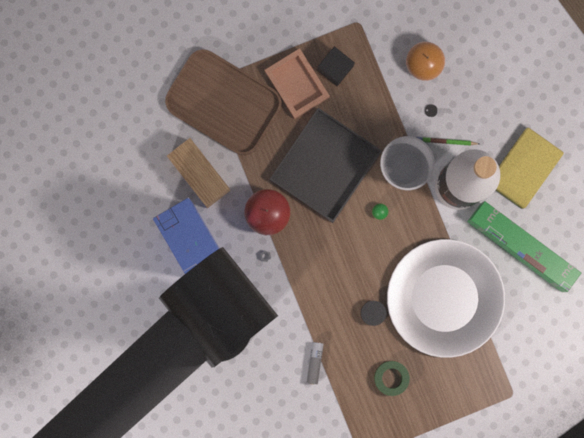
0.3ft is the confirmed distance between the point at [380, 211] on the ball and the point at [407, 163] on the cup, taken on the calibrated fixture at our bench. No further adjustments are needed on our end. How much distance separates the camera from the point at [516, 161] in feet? 7.2
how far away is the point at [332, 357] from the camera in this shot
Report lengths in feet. 7.2
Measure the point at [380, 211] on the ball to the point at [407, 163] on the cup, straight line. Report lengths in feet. 0.3
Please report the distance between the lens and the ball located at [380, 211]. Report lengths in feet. 7.2
